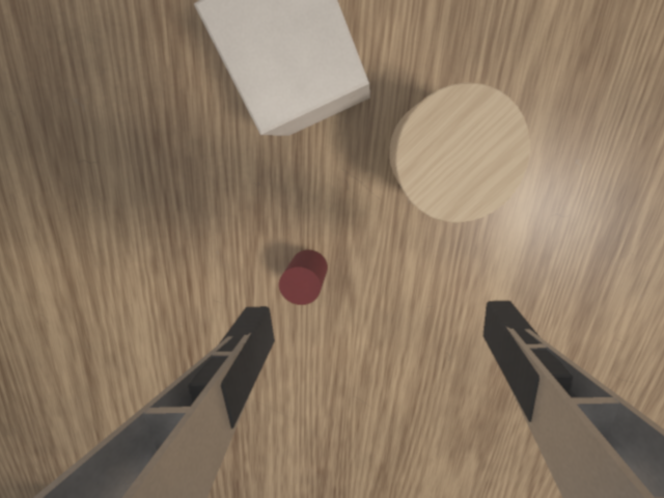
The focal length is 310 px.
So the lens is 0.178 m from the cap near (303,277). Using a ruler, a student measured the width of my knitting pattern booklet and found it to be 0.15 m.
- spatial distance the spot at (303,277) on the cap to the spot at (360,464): 0.19 m
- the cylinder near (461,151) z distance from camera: 0.123 m
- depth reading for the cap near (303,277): 0.178 m
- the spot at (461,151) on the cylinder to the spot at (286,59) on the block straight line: 0.077 m
